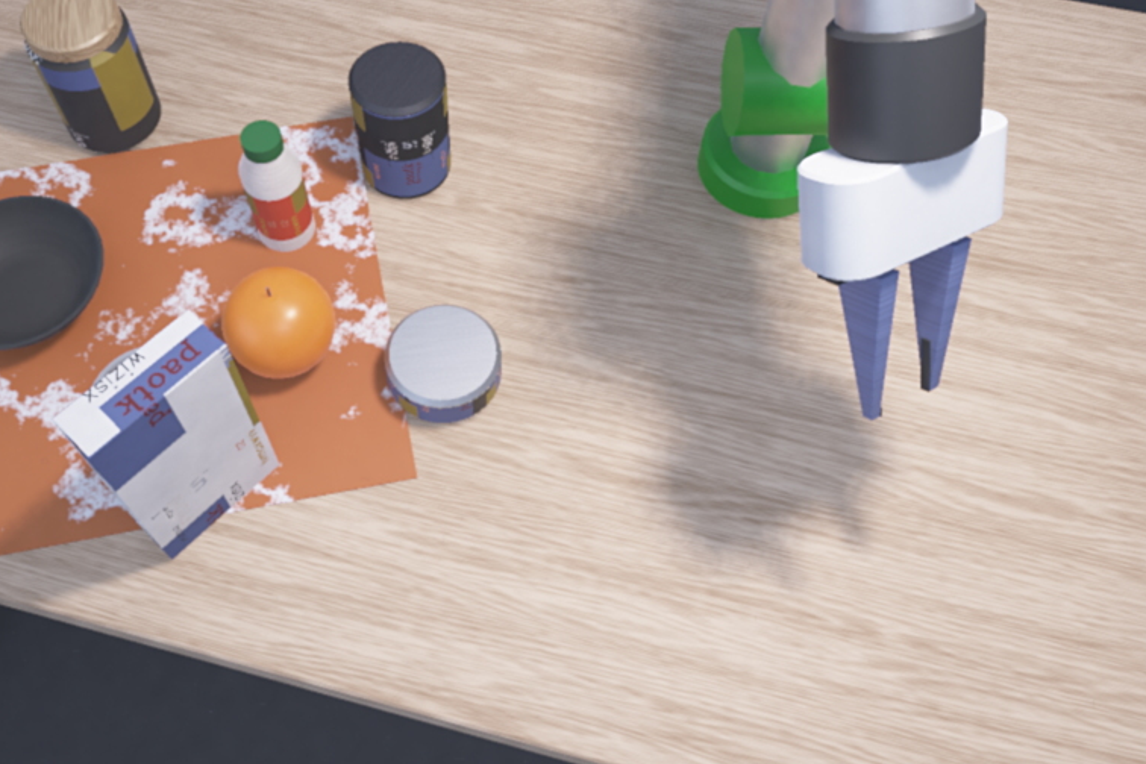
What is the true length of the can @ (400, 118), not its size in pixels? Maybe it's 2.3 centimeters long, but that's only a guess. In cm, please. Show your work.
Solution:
Depth ~ 86.0 cm
Opposite edges: (395, 41), (404, 198)
Apparent size = sqrt((404 - 395)**2 + (198 - 41)**2) = 157 px
Focal length ~ 1100 px
Physical size = depth * apparent size / focal length = 86.0 * 157 / 1100 = 12.3 cm
